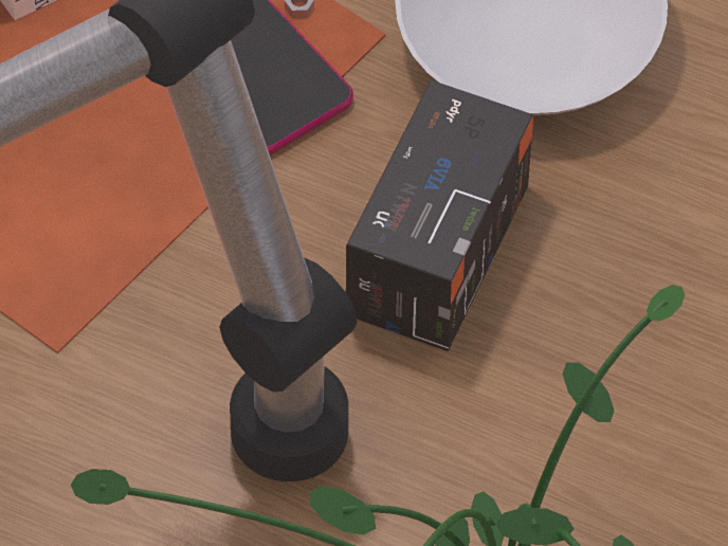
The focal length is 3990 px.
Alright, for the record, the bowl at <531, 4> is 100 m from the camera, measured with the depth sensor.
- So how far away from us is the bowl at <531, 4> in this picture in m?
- About 2.49 m, going by the photo. Is 100 m a typo?
